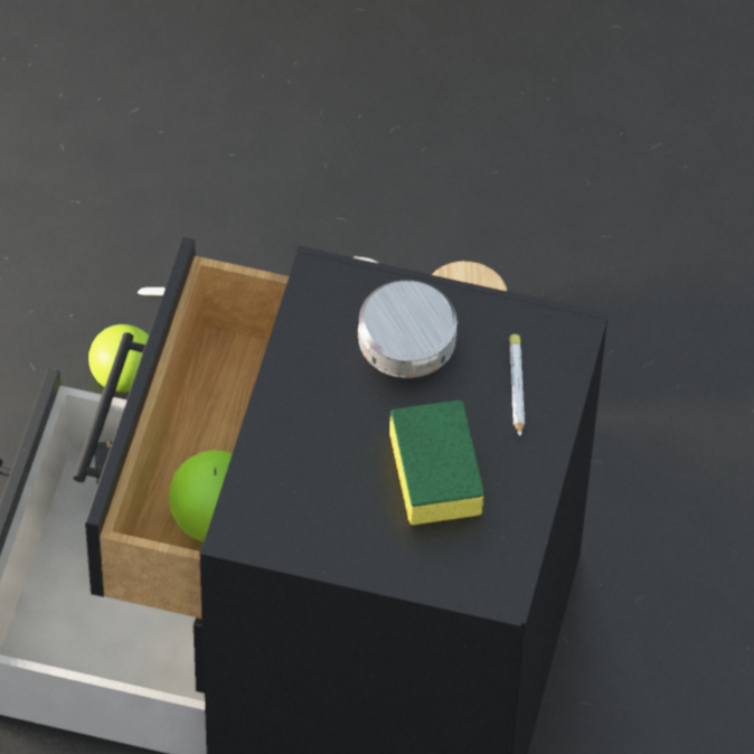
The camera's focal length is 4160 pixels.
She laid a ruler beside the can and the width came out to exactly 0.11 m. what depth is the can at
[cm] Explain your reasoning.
Real size ≈ 11.0 cm (given)
Edge pixels: (359, 328), (455, 328)
Apparent size = 455 - 359 = 96 px
Depth = focal length × real size / apparent size = 4160 × 11.0 / 96 = 476.7 cm
